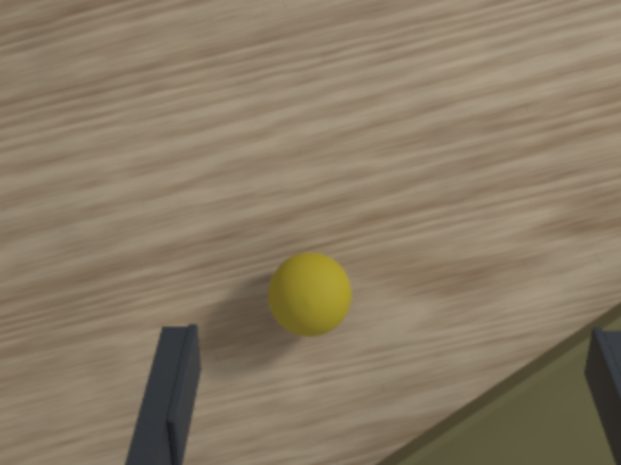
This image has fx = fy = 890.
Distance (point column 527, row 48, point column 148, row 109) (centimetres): 20.4
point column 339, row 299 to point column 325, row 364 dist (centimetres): 5.7
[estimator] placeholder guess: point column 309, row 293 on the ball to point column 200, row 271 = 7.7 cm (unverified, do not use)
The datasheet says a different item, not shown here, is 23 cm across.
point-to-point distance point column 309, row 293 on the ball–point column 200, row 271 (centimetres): 7.2
